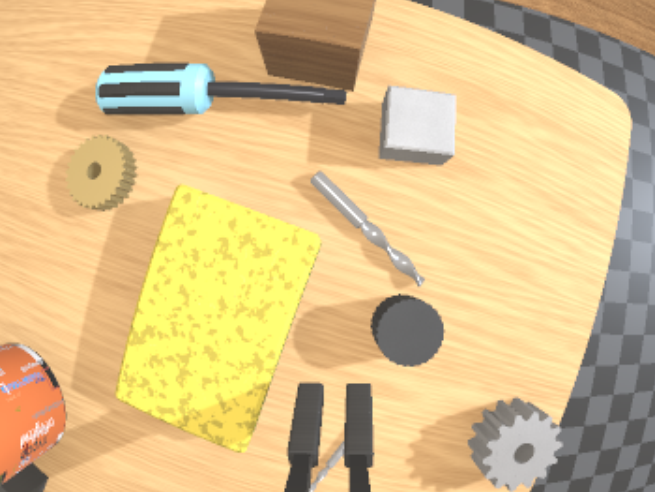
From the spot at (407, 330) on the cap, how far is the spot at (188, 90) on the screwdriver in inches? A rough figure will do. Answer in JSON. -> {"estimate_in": 6}
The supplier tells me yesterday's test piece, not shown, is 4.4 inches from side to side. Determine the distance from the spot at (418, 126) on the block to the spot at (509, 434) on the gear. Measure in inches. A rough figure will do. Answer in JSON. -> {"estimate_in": 6}
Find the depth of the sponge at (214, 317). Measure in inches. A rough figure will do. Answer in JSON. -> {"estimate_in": 6}
